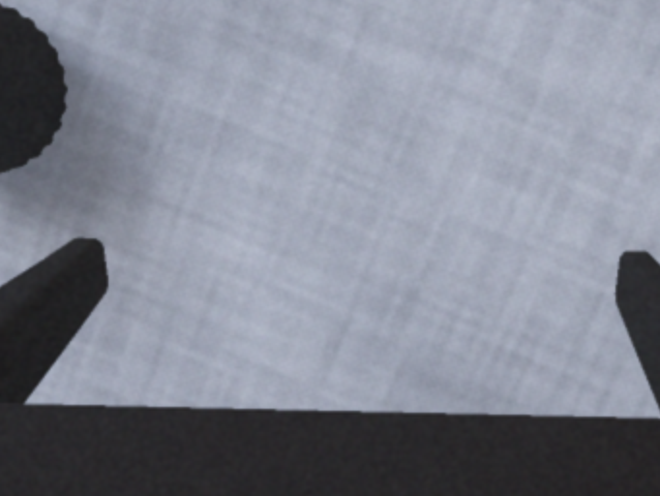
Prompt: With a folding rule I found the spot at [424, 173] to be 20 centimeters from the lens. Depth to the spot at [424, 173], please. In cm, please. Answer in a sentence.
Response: The spot at [424, 173] has a depth from the camera of 20 cm.

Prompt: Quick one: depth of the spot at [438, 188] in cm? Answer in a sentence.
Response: The spot at [438, 188] sits 20 cm from the camera.

